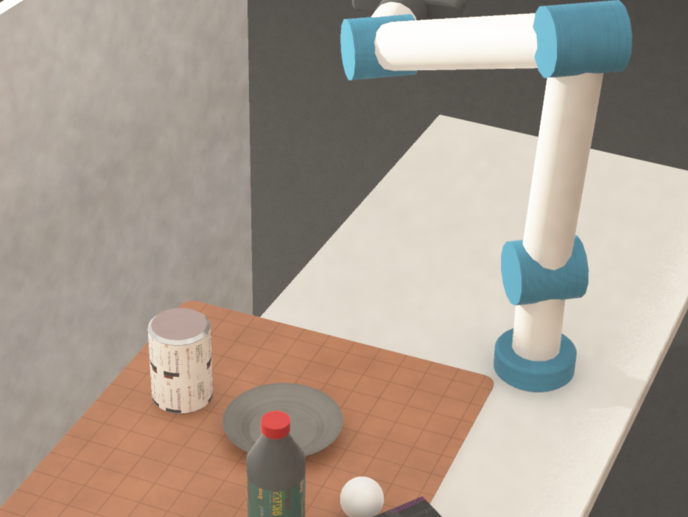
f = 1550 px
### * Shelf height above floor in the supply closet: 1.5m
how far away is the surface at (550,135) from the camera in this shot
around 1.7m

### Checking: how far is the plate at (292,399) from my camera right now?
around 1.9m

